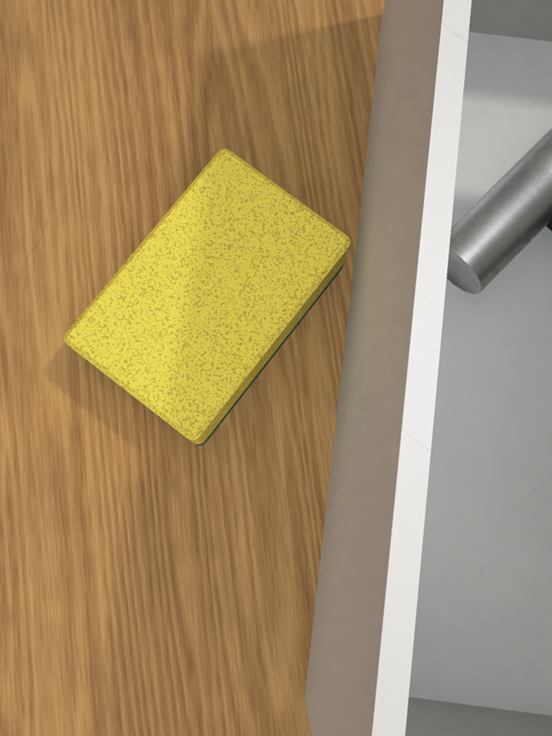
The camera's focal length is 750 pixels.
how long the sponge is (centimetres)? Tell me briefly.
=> Roughly 10 cm at its longest.
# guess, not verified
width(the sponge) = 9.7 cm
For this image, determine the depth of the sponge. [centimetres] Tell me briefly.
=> 29 cm, roughly.
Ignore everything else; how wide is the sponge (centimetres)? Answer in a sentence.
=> It's about 6.8 cm across.
